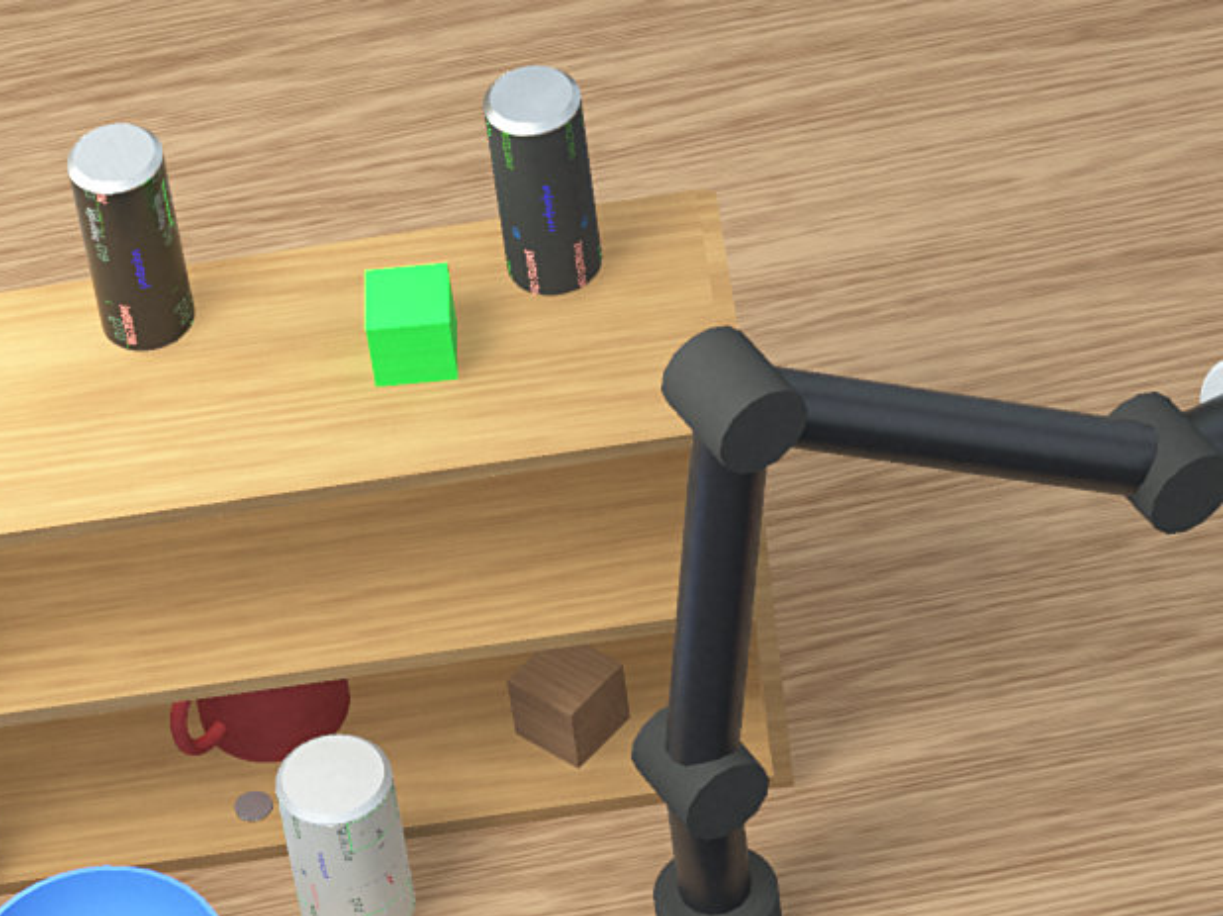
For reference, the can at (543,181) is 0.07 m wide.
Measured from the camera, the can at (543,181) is 4.82 m away.
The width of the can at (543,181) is 0.07 m.
